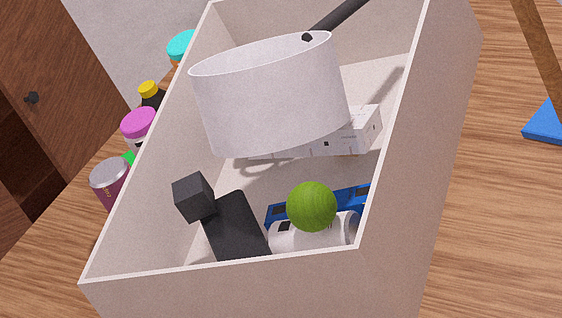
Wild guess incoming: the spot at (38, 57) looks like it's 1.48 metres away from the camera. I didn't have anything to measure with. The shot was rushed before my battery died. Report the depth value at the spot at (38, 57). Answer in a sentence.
That's 3.02 metres.
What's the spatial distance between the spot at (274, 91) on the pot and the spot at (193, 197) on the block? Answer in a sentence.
That's roughly 0.21 metres.
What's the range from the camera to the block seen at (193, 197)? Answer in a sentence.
It's 1.9 metres away.
